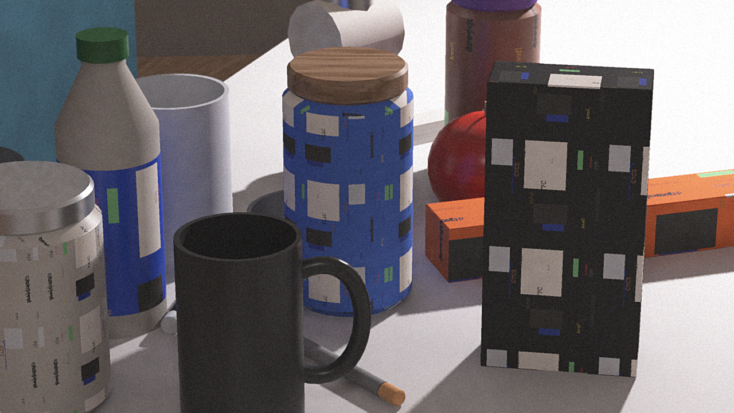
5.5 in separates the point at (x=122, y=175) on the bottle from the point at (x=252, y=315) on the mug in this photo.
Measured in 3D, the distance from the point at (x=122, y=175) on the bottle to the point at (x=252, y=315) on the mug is 5.5 in.
